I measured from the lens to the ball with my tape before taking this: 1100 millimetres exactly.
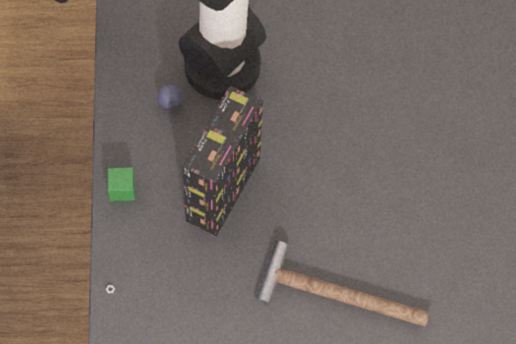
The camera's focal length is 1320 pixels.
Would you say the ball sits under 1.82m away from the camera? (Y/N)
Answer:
Y
